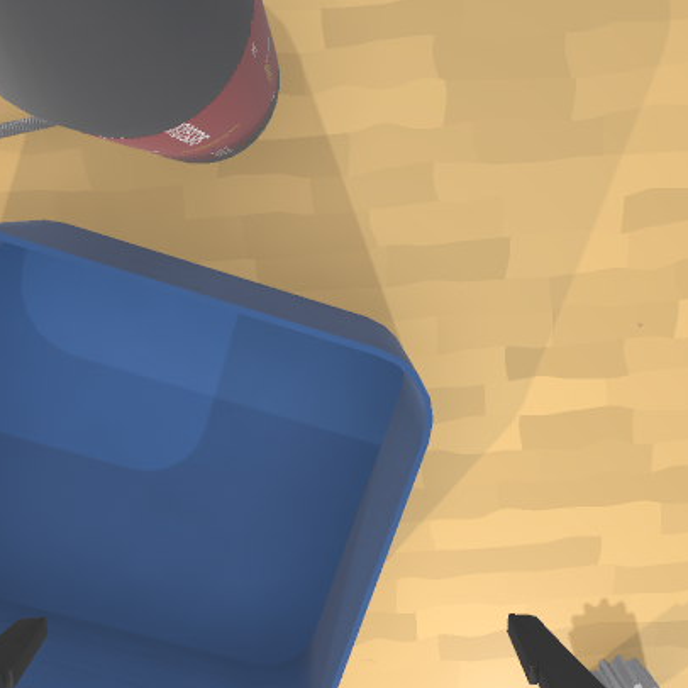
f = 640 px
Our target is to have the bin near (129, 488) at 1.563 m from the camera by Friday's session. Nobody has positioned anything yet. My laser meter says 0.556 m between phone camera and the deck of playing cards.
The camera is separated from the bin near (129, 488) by 0.256 m.
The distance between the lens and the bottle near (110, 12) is 0.1 m.
